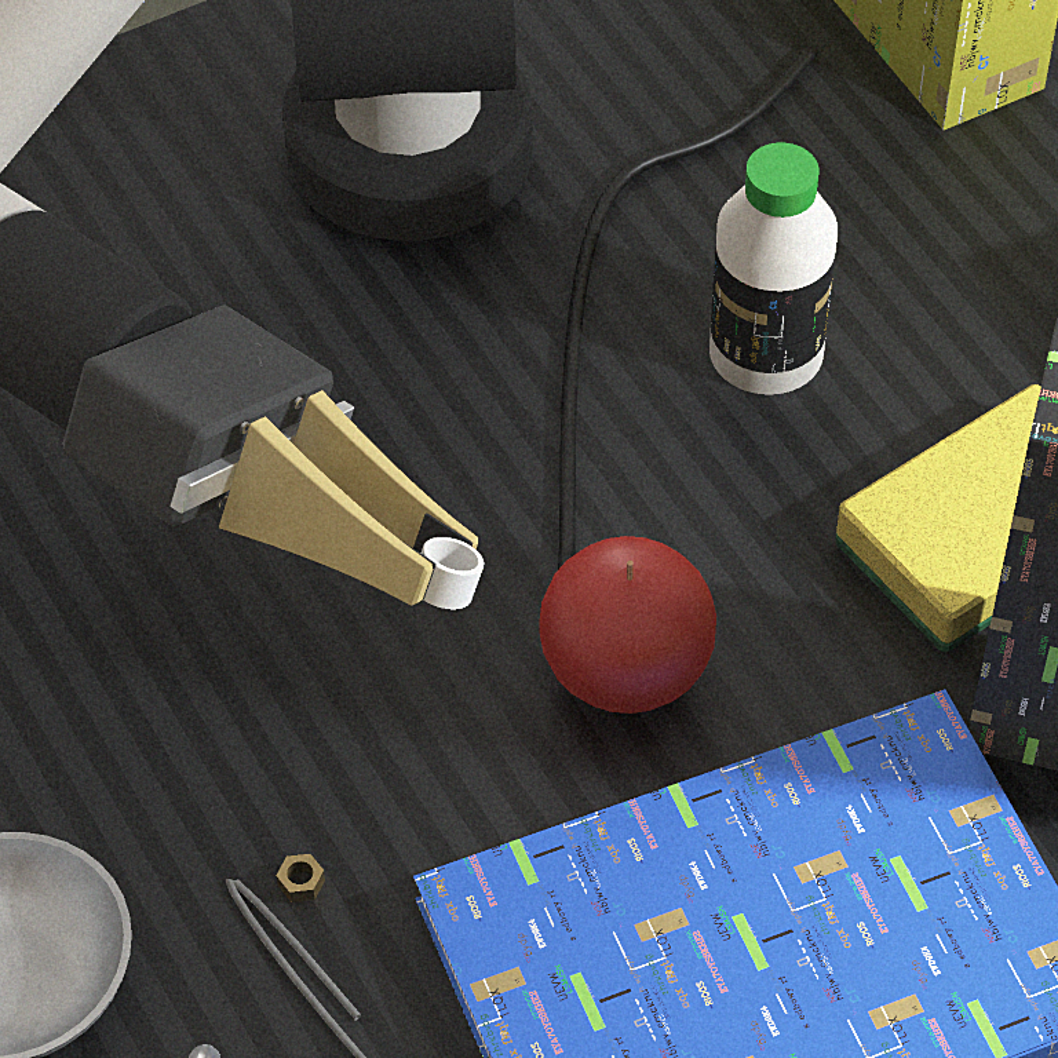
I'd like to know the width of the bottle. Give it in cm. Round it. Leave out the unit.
5

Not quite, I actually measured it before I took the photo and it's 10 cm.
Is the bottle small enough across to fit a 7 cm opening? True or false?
false

